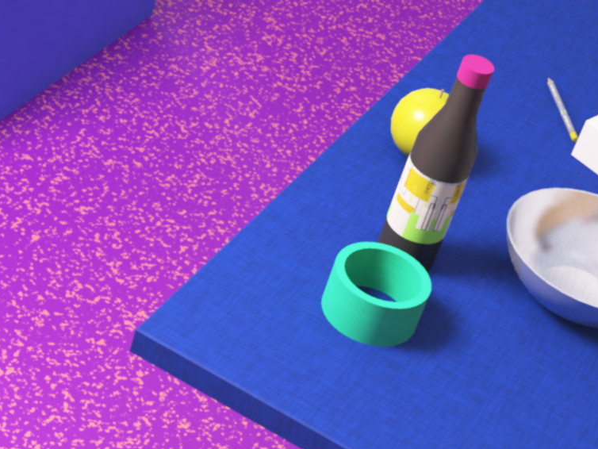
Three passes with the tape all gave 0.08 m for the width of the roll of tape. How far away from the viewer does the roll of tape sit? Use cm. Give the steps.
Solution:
Actual span = 8.0 cm, as given
Endpoints: (330, 276), (421, 312)
Apparent span = sqrt((421 - 330)^2 + (312 - 276)^2) = 98 px
Focal length ≈ 1810 px
Depth = focal length * actual span / apparent span = 1810 * 8.0 / 98 = 147.8 cm
